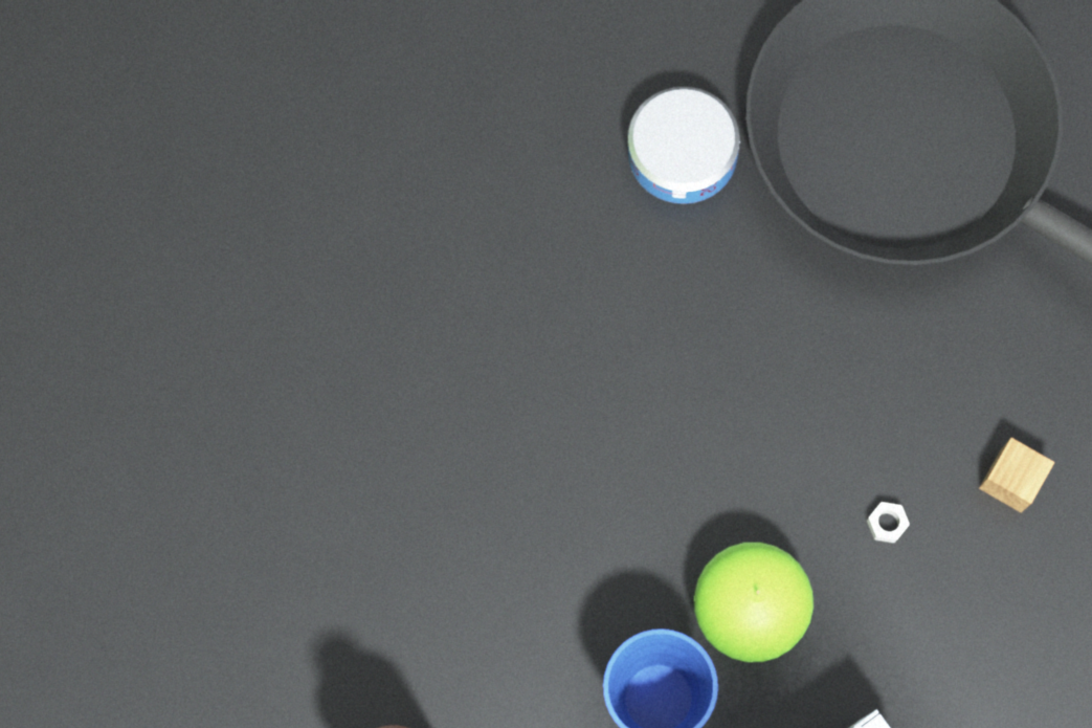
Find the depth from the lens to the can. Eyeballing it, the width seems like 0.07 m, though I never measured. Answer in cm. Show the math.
True span ≈ 8.3 cm
Opposite edges: (628, 145), (738, 145)
Span in pixels = 738 - 628 = 110 px
Focal length ≈ 1820 px
Depth = focal length · true span / span in pixels = 1820 · 8.3 / 110 = 137.3 cm
